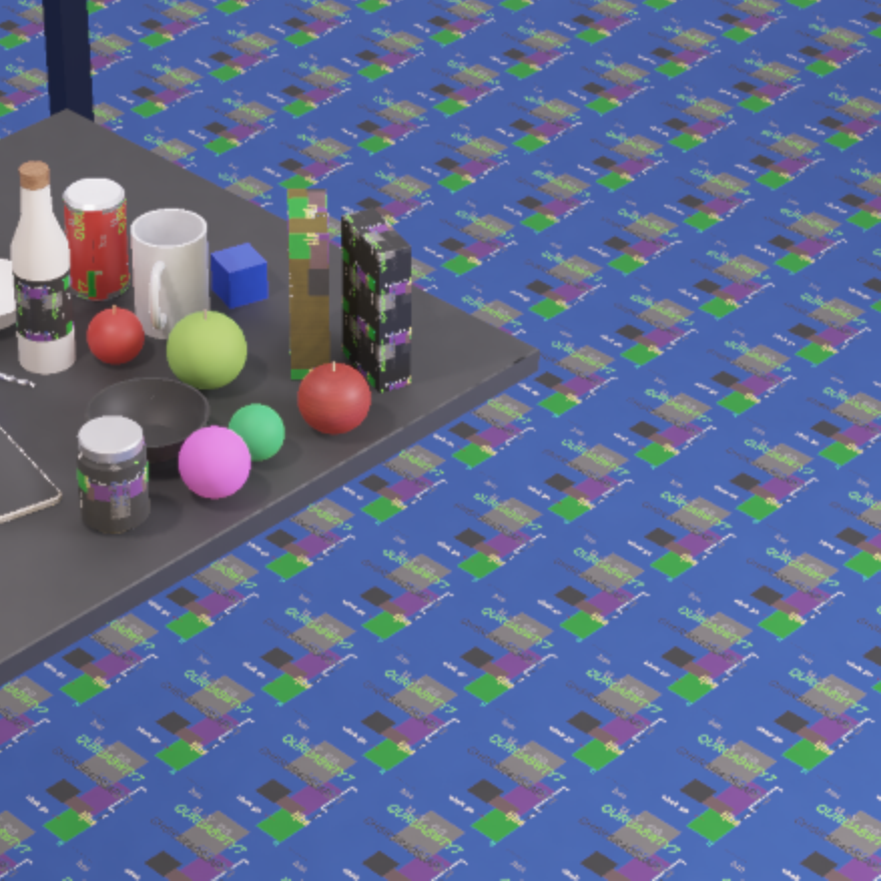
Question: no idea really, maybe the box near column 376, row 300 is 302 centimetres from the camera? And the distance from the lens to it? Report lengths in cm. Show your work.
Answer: True size ≈ 18.4 cm
Endpoints: (376, 211), (376, 388)
Apparent size = 388 - 211 = 177 px
Focal length ≈ 2990 px
Distance from the camera = focal length × true size / apparent size = 2990 × 18.4 / 177 = 310.8 cm
